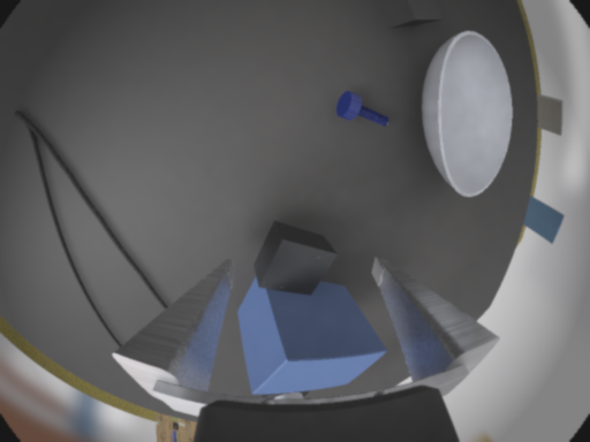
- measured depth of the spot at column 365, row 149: 15.7cm
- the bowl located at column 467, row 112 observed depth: 16.2cm
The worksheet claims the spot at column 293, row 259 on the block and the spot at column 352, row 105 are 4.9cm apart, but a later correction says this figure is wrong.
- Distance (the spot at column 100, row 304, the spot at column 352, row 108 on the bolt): 27.9cm
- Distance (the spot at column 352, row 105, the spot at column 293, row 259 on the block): 10.9cm
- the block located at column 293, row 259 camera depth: 14.9cm
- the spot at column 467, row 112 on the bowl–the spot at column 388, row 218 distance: 15.2cm
